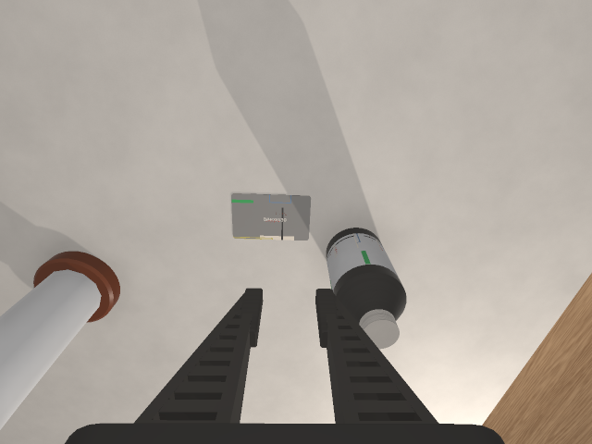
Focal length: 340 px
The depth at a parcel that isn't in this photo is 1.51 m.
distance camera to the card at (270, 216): 0.37 m
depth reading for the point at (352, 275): 0.3 m
